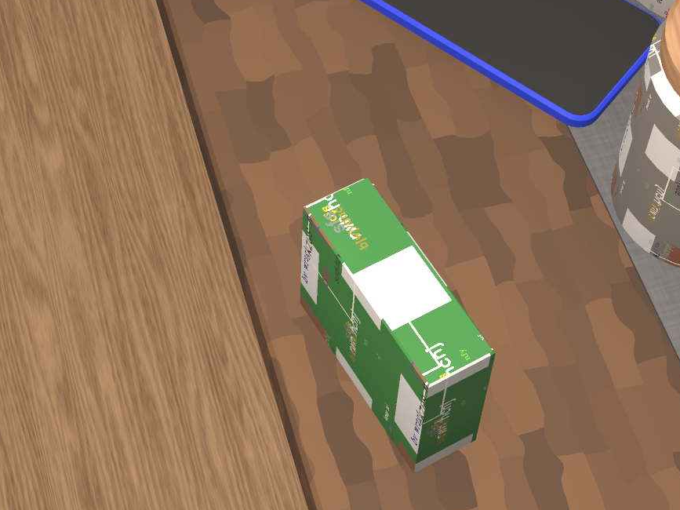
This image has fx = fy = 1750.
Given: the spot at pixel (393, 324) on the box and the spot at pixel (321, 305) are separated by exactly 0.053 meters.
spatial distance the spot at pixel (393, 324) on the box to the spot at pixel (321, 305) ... 0.053 meters
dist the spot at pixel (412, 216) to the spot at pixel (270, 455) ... 0.567 meters
